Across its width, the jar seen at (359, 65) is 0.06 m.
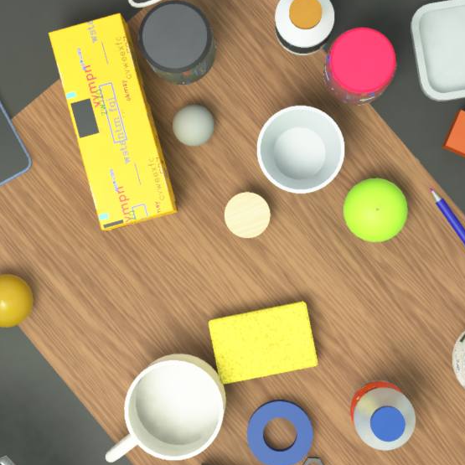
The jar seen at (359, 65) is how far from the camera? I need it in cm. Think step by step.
Real size = 6.0 cm (from the question)
Edges: (330, 47), (387, 85)
Apparent size = sqrt((387 - 330)^2 + (85 - 47)^2) = 69 px
Focal length: about 1690 px
Depth = focal length * real size / apparent size = 1690 * 6.0 / 69 = 147.0 cm
